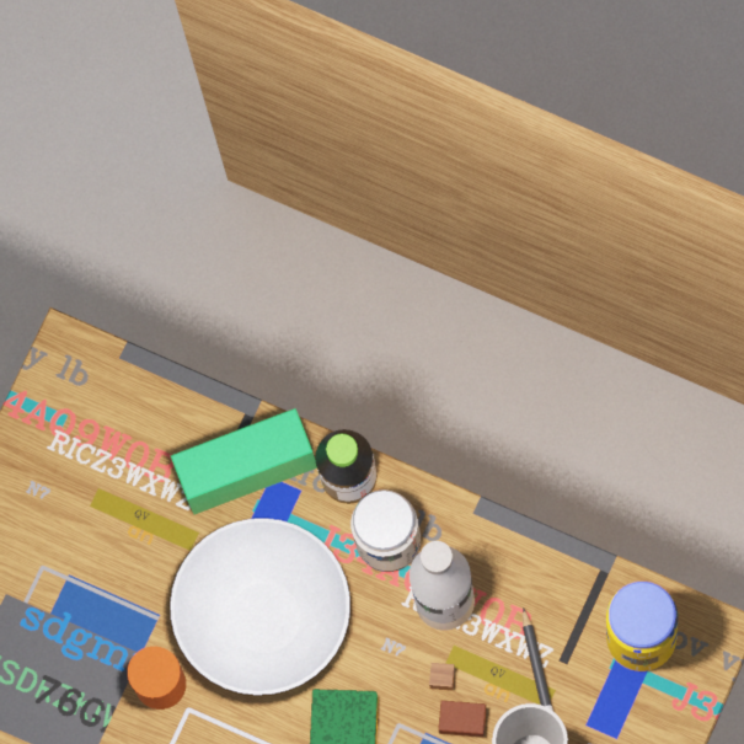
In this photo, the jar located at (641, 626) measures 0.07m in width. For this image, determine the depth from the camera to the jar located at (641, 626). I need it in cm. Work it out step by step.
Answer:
Actual span = 7.0 cm (from the question)
Edges: (606, 626), (676, 626)
Apparent span = 676 − 606 = 70 px
Focal length ≈ 4620 px
Distance from the camera = focal length × actual span / apparent span = 4620 × 7.0 / 70 = 462.0 cm
